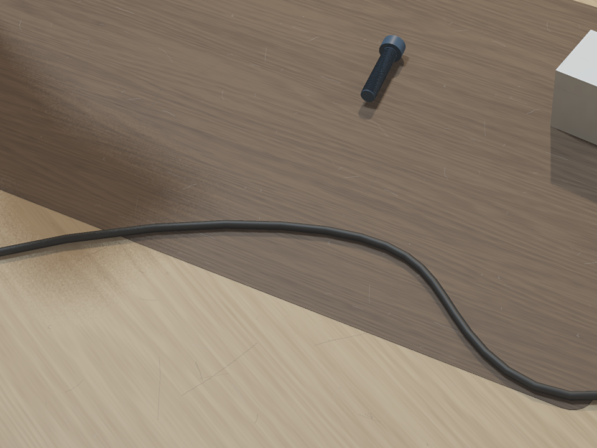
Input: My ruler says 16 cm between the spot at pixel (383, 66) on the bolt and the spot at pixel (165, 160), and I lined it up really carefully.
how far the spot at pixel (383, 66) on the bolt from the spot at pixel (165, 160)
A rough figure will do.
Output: 16 cm.
